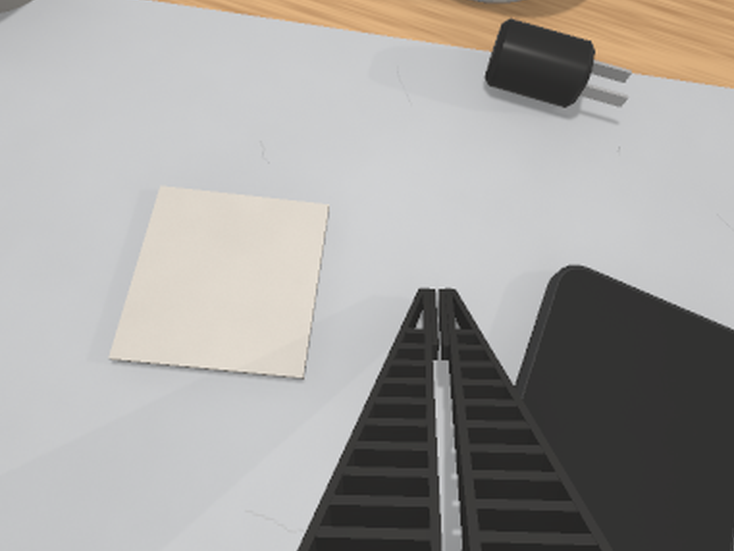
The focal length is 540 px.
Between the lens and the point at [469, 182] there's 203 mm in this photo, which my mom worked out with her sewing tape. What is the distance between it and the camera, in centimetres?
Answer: 20.3 centimetres.
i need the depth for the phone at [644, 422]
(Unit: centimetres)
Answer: About 17.1 centimetres.
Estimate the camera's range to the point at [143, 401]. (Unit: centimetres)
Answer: About 17.7 centimetres.
